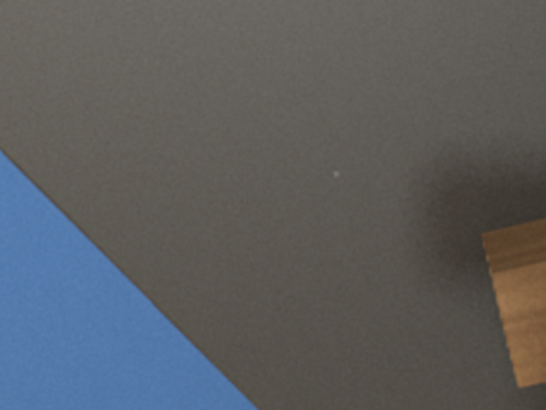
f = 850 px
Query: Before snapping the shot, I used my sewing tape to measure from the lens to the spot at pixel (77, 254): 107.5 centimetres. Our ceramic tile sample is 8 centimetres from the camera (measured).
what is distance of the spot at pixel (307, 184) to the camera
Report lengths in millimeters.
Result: 282 mm
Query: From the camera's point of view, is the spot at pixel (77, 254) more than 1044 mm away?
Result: Yes
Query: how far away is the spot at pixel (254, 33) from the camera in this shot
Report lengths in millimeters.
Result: 271 mm
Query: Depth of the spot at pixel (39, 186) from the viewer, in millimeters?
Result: 296 mm
